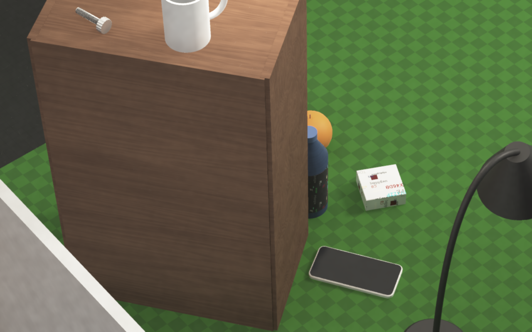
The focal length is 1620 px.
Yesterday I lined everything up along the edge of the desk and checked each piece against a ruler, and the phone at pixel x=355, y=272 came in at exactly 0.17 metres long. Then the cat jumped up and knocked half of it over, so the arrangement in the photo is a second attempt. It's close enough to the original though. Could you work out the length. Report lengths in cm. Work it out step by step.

Actual span = 17.0 cm (given)
Answer: 17.0 cm
